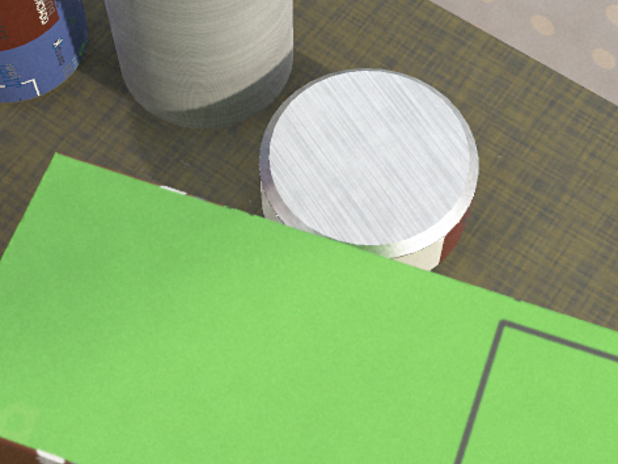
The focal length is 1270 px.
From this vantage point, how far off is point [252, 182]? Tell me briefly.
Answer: Point [252, 182] sits about 20.6 inches away.
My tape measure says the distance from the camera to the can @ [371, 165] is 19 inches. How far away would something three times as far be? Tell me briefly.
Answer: That would be 57 inches.
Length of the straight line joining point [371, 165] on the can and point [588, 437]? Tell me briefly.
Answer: Straight line: 9.6 inches.
